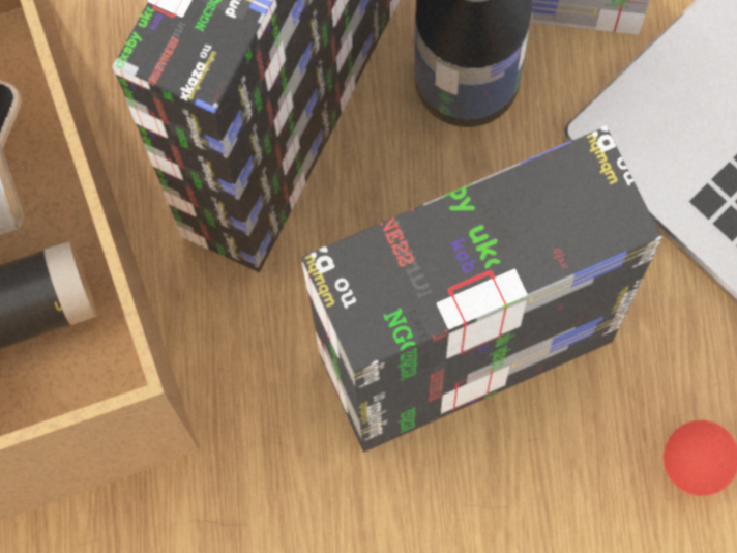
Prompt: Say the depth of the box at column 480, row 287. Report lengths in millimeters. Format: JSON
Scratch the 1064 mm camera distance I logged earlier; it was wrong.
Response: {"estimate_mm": 893}

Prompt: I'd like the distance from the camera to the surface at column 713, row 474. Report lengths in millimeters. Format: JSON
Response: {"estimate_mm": 1053}

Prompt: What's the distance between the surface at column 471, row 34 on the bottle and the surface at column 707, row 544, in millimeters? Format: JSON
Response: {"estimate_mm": 318}

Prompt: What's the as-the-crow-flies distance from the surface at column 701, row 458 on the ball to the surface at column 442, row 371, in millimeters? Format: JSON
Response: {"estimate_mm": 174}

